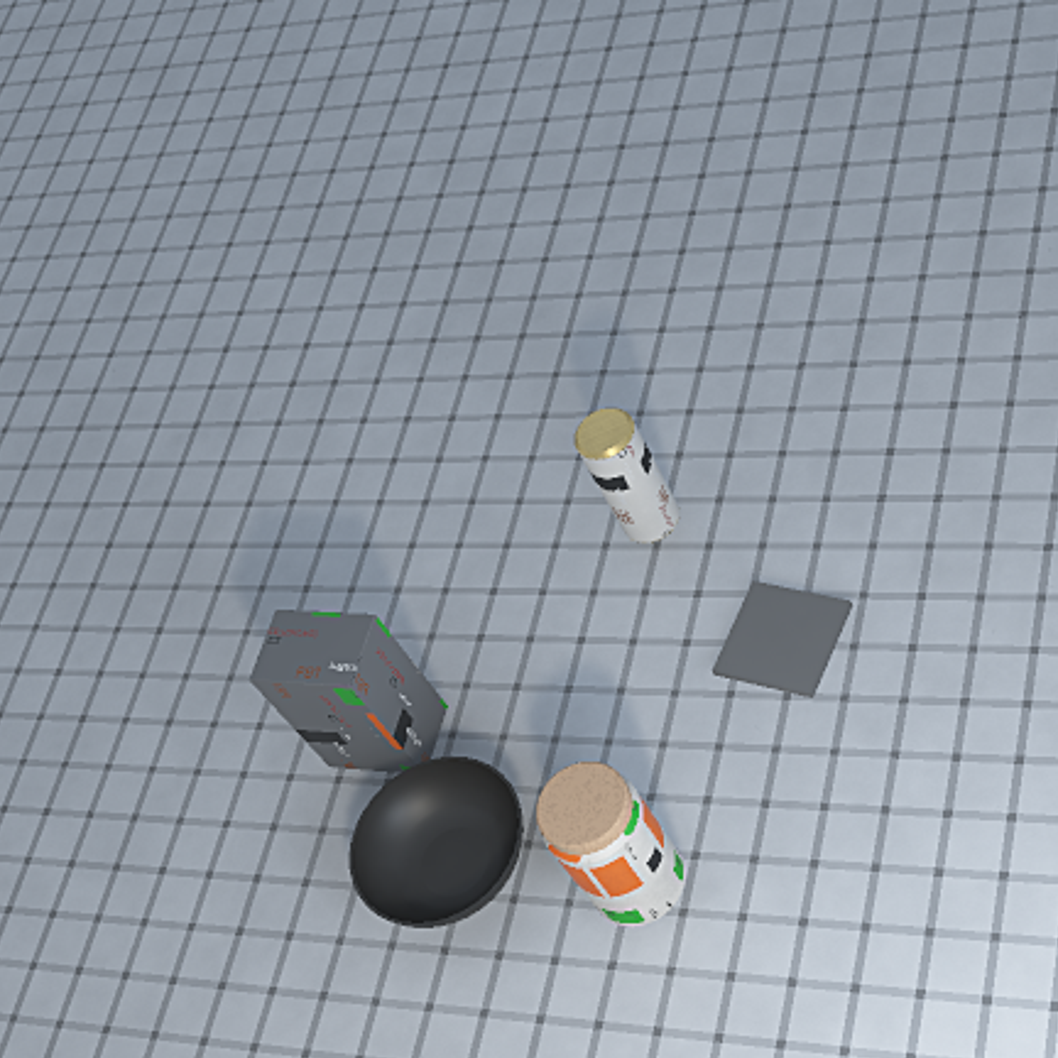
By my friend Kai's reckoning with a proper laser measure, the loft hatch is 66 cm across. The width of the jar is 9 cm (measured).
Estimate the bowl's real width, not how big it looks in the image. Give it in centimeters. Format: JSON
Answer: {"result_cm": 17}
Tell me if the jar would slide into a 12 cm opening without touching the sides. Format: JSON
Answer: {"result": true}
